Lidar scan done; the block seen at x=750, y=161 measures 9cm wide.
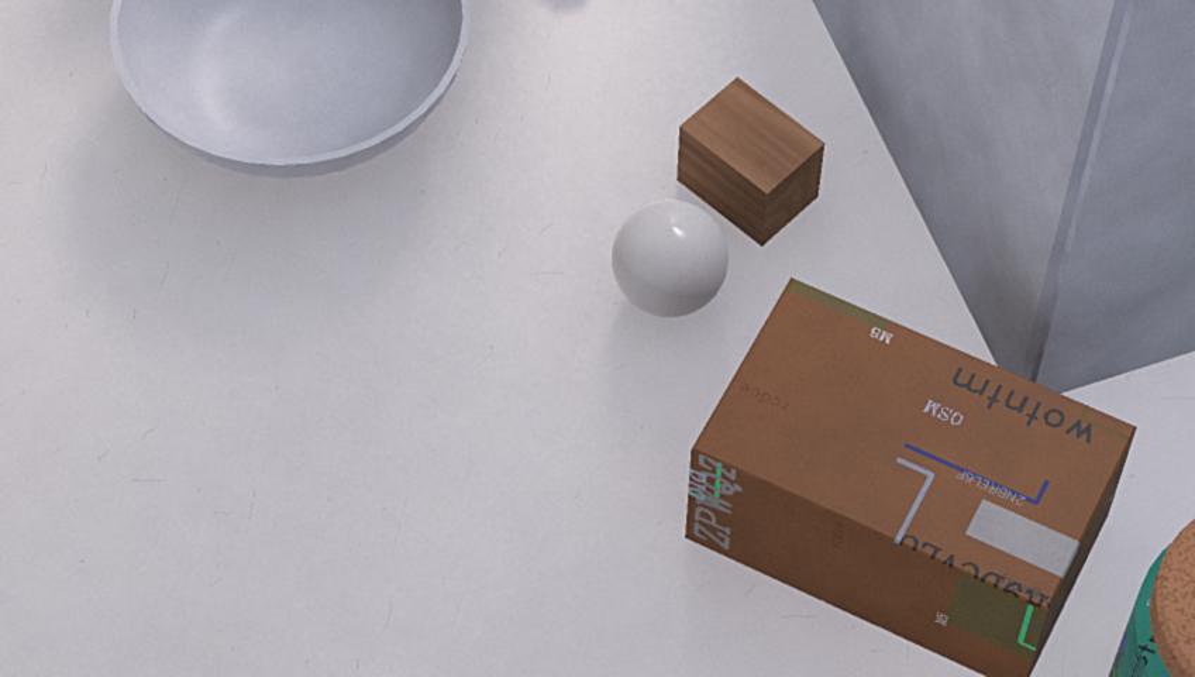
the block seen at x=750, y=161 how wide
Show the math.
Physical size ≈ 9.0 cm (from the question)
So the width is 9.0 cm.
